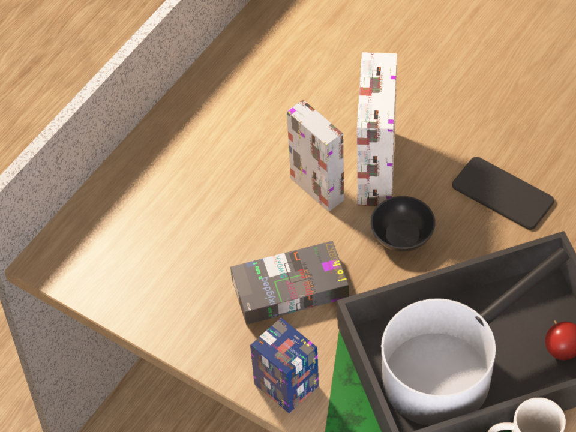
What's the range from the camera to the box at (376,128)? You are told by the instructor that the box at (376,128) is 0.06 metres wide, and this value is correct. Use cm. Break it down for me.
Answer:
True span ≈ 6.0 cm (given)
Edges: (357, 128), (394, 130)
Span in the image = √((394 - 357)² + (130 - 128)²) = 37 px
Focal length ≈ 1690 px
Distance = focal length × true span / span in the image = 1690 × 6.0 / 37 = 274.1 cm
